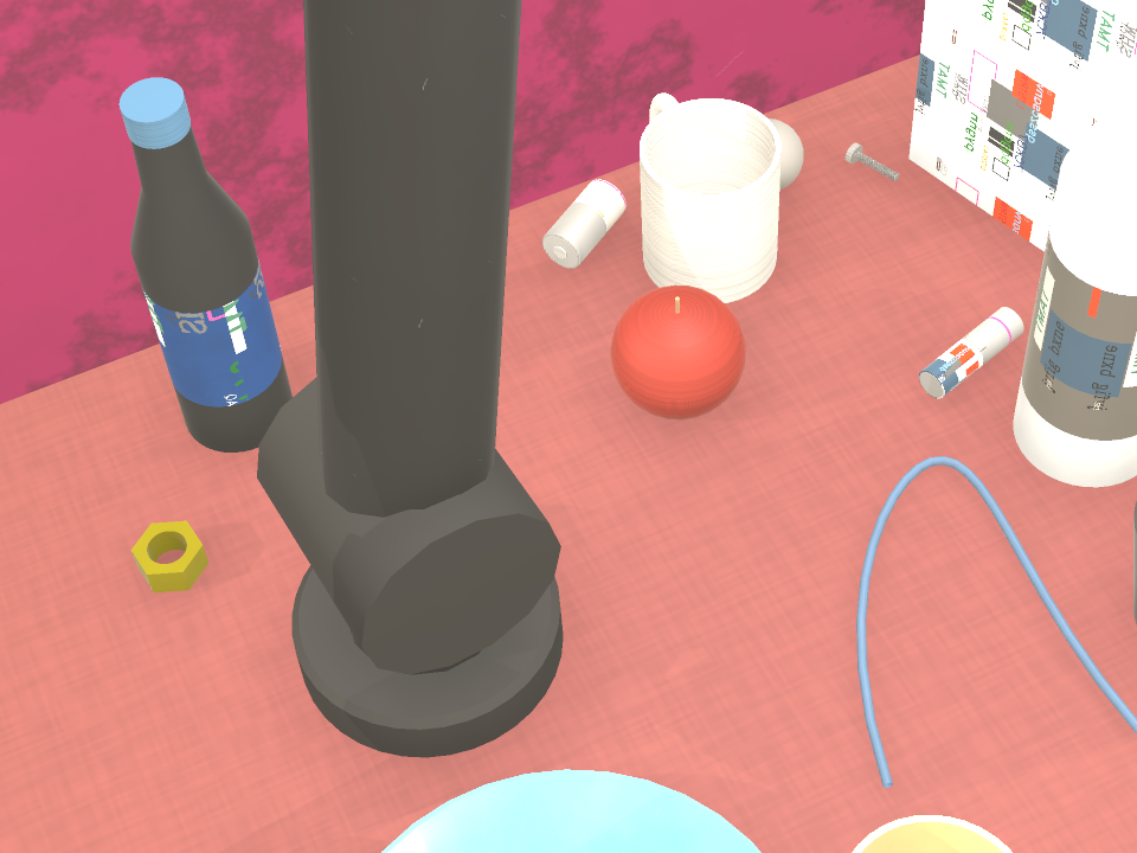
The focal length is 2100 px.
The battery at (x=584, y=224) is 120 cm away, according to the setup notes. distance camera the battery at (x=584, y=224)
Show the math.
Depth: about 120.0 cm (as stated)
So the depth is 120.0 cm.
